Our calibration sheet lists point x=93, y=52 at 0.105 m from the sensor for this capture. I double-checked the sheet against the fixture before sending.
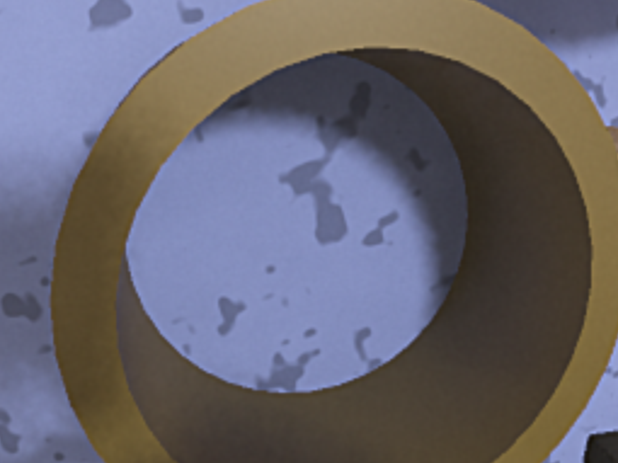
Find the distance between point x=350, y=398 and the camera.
around 0.125 m

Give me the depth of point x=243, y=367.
around 0.125 m

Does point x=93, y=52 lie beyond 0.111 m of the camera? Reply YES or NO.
NO

